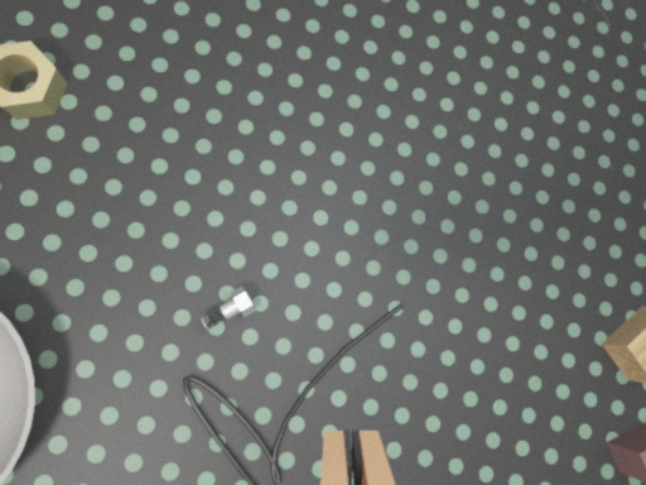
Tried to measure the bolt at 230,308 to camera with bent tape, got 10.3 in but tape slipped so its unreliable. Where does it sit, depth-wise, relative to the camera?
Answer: 11.6 in
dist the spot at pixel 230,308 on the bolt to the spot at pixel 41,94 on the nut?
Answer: 6.7 in
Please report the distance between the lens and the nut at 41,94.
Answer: 11.2 in
